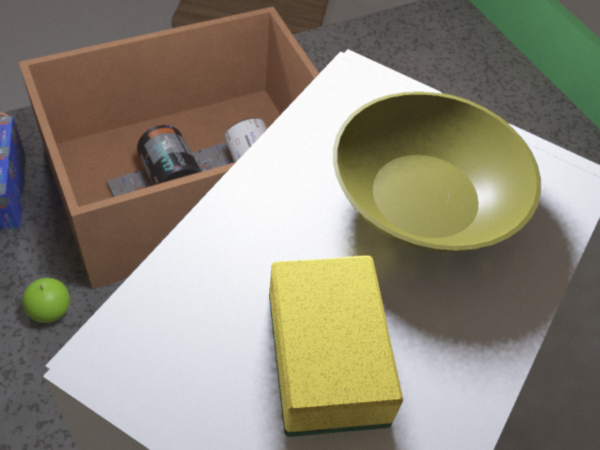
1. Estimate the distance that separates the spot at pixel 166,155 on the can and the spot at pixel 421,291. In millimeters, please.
approximately 683 mm
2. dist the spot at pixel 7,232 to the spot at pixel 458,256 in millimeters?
approximately 802 mm
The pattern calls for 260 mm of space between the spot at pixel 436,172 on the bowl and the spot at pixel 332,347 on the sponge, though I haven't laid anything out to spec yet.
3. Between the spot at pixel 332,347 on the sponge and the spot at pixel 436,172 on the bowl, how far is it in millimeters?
approximately 172 mm
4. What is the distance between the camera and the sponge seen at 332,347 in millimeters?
approximately 365 mm
